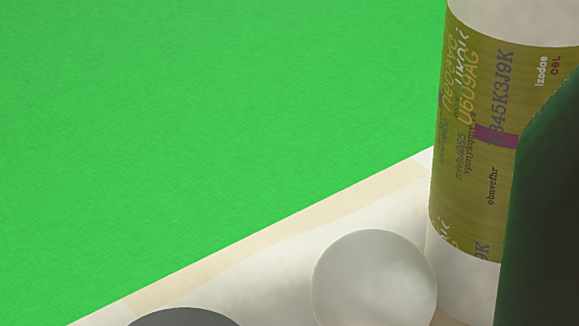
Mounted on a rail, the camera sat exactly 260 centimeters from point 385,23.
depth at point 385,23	260 centimeters.
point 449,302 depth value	58.5 centimeters.
